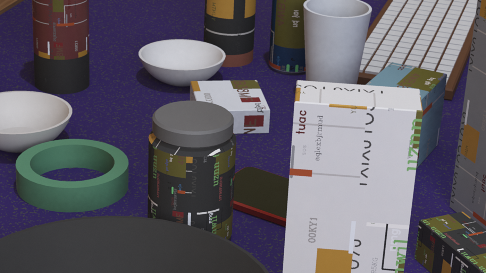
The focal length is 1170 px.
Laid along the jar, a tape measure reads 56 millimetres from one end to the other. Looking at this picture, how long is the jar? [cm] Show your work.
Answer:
Physical size ≈ 5.6 cm (your figure)
There's nothing to calculate: the length is 5.6 cm.
